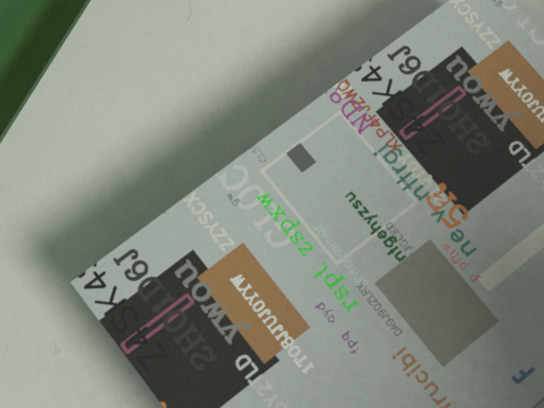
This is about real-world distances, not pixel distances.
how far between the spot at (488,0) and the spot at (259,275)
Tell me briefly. Looks like 4.8 in.
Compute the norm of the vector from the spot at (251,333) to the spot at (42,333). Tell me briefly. Looks like 3.1 in.
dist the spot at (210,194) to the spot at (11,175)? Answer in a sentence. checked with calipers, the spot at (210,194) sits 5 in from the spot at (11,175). You said it's 5 in.
